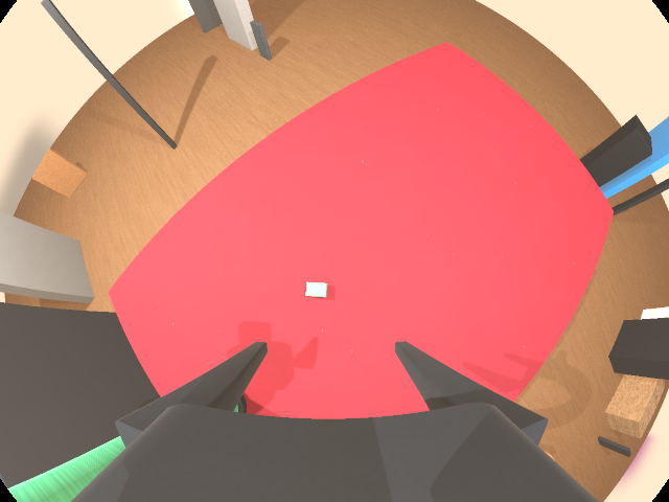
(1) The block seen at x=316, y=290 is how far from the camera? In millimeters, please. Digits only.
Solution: 392
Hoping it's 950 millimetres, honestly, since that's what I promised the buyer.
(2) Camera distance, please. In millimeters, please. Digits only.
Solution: 392
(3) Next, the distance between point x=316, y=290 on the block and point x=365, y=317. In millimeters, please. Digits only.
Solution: 91
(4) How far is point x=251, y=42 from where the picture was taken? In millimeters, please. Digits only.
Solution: 1682
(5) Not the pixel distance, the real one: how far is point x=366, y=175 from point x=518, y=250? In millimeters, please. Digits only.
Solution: 339
